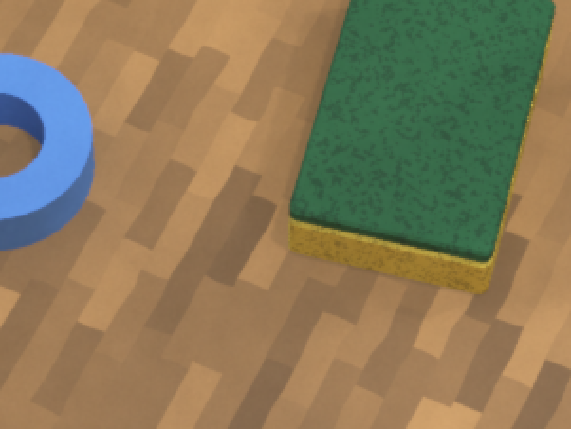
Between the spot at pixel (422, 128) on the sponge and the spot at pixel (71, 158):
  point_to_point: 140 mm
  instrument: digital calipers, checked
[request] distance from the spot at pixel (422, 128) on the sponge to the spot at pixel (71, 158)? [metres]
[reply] 0.14 m
